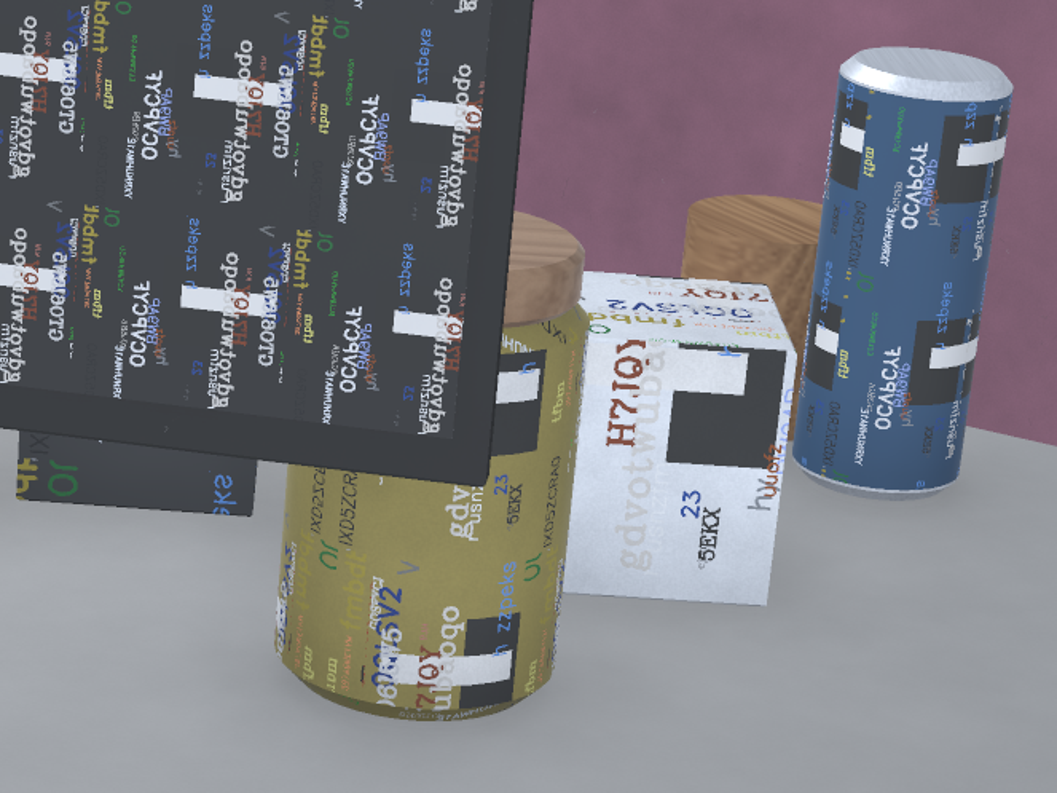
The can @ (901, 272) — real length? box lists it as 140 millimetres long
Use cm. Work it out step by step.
Actual size ≈ 14.0 cm (from the question)
Answer: 14.0 cm
